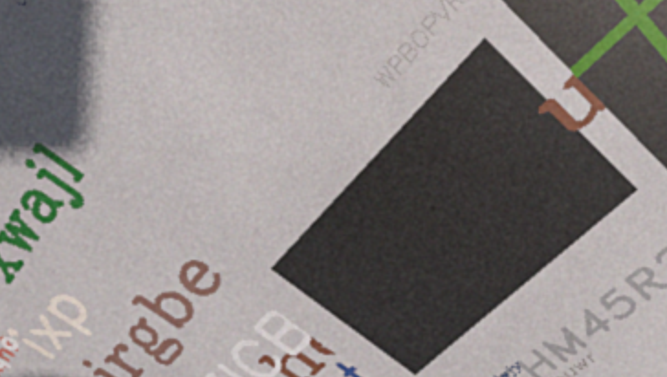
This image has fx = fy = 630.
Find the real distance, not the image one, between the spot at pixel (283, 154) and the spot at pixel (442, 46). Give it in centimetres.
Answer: About 4 cm.
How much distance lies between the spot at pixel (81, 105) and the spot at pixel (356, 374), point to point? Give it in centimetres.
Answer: ~9 cm
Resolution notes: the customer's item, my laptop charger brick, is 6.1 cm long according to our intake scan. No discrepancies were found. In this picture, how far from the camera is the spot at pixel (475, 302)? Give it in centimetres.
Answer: Close to 15 cm.
